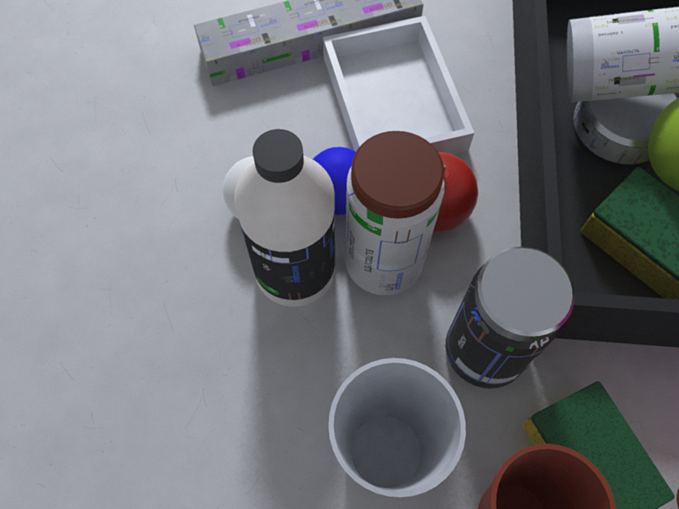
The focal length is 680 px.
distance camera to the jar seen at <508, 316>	0.412 m
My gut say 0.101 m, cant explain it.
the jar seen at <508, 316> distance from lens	0.412 m
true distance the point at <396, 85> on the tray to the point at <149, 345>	0.326 m
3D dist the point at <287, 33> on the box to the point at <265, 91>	0.057 m
